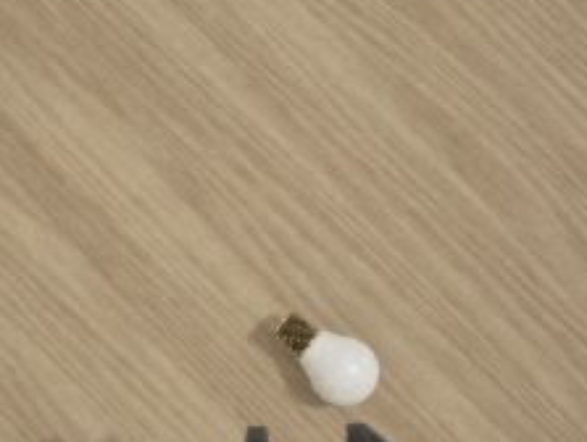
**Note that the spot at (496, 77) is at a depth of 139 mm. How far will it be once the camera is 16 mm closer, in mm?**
123

